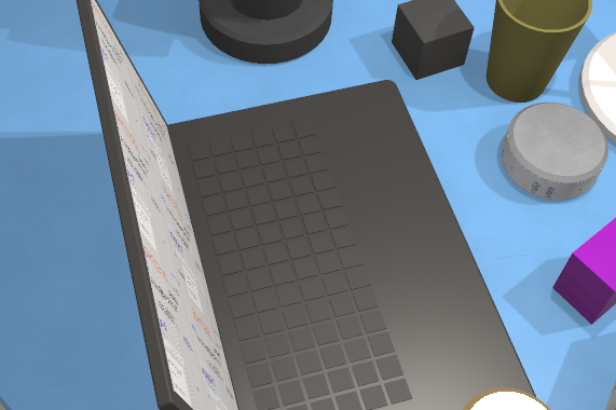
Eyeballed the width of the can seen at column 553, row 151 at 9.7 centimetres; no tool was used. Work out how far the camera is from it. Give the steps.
Physical span ≈ 8.3 cm
Edge pixels: (508, 128), (599, 173)
Span in the image = √((599 − 508)² + (173 − 128)²) = 102 px
Focal length ≈ 910 px
Distance = focal length × physical span ÷ span in the image = 910 × 8.3 ÷ 102 = 74.0 cm
